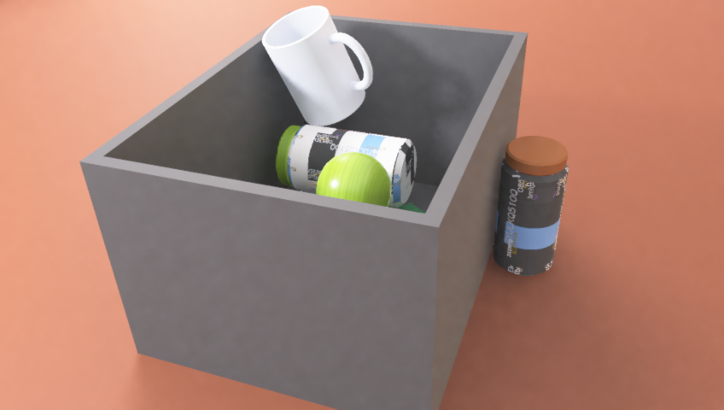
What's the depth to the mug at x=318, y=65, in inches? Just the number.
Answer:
29.2
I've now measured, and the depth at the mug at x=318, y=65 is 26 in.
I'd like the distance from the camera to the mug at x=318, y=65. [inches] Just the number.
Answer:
26
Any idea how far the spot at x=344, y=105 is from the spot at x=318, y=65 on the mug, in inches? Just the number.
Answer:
2.2
